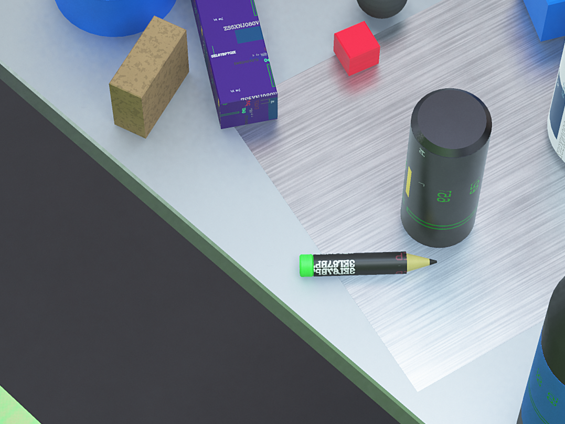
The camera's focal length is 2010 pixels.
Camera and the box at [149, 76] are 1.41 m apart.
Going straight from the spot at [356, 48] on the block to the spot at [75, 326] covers 0.99 m.
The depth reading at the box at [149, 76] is 1.41 m.
